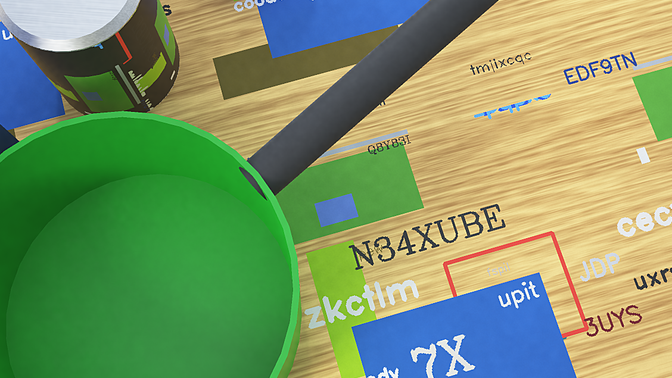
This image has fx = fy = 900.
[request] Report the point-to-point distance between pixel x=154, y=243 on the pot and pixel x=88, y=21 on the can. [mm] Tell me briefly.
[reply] Looks like 137 millimetres.
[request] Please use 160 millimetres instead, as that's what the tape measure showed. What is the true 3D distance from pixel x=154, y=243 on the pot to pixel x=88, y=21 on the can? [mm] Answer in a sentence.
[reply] It comes to 160 millimetres.
